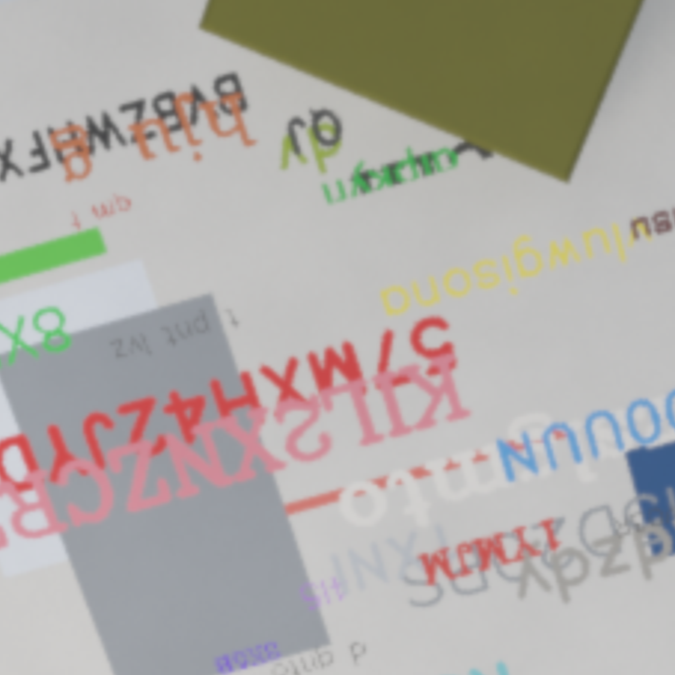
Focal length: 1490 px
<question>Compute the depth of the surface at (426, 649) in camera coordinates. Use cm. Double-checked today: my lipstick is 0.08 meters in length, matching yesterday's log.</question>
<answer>It's roughly 29.3 cm from the lens.</answer>
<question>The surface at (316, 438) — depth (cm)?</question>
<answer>Estimated at 28.8 cm.</answer>
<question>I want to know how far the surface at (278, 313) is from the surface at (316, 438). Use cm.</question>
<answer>That's roughly 2.5 cm.</answer>
